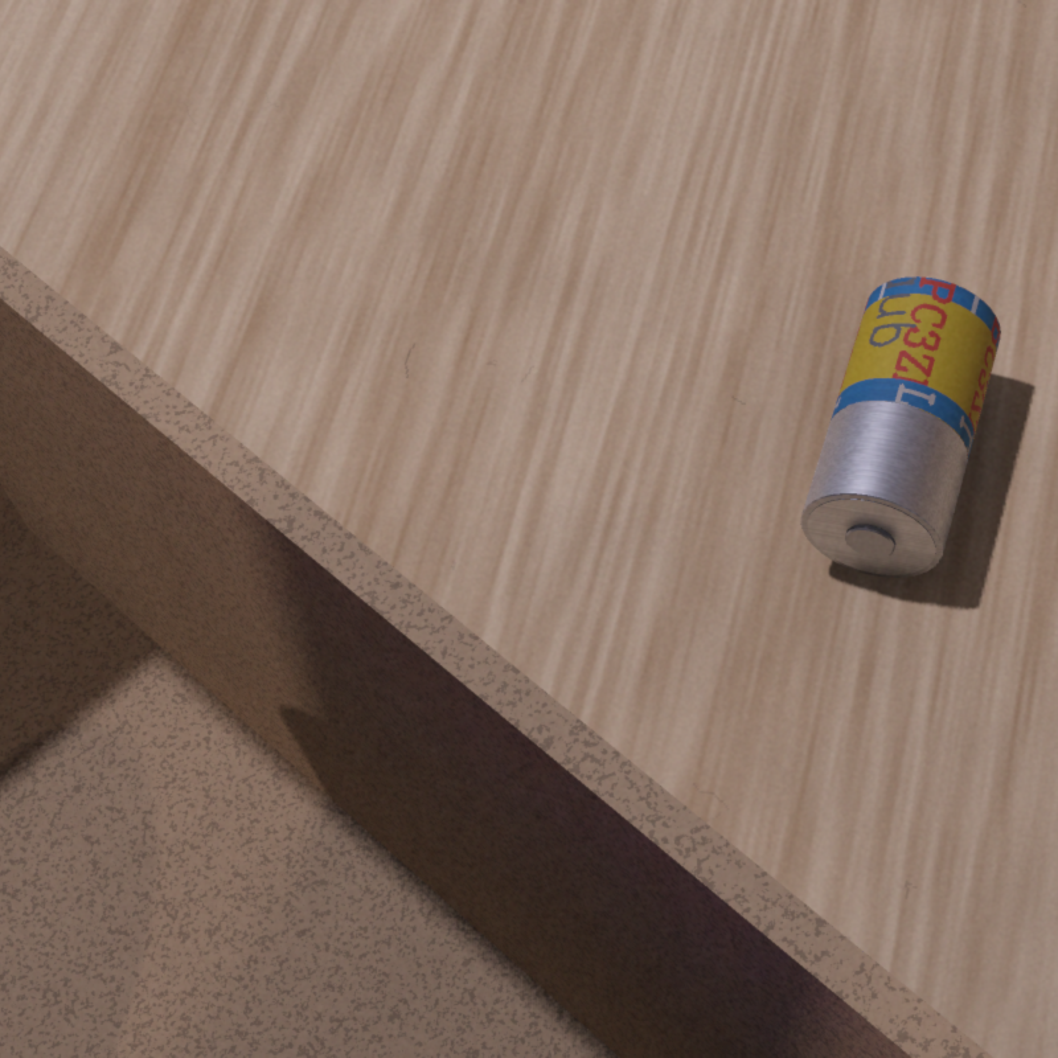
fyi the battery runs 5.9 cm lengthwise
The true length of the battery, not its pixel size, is 5.9 cm.
